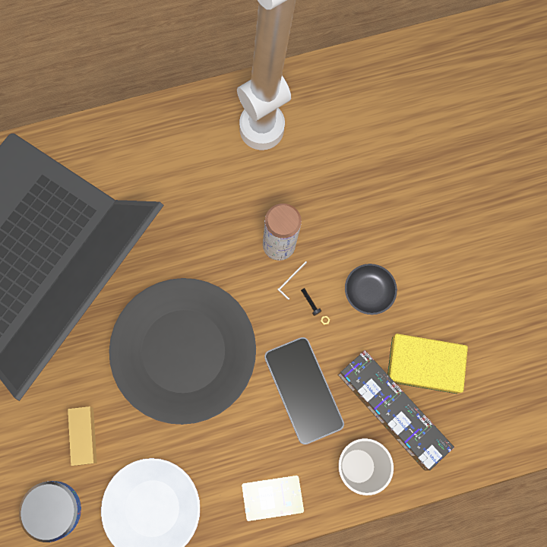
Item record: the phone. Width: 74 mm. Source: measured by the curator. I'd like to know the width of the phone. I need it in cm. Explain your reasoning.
Physical span ≈ 7.4 cm (from the question)
Answer: 7.4 cm
